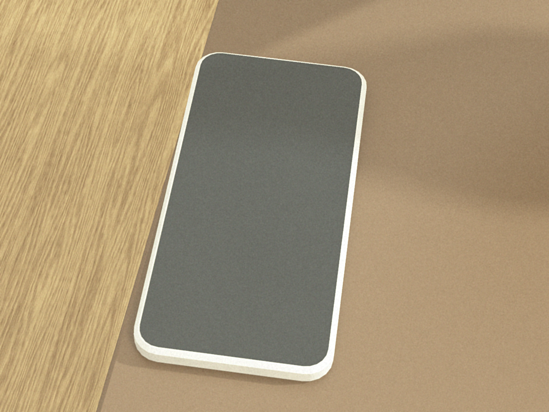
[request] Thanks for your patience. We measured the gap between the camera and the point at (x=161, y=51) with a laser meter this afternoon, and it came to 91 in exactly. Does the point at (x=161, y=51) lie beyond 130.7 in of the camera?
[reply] No
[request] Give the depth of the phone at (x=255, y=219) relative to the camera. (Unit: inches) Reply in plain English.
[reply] 23.7 in from the camera.
